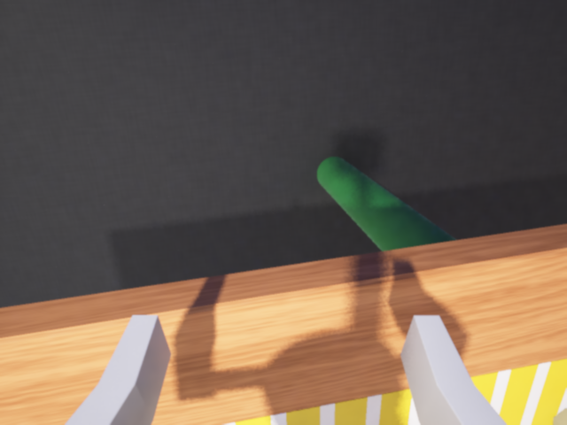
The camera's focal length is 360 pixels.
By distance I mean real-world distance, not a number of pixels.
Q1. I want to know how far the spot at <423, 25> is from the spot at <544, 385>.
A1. Estimated: 85.8 centimeters.

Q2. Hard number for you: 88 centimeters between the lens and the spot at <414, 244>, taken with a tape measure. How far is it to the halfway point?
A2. It works out to 44 centimeters.

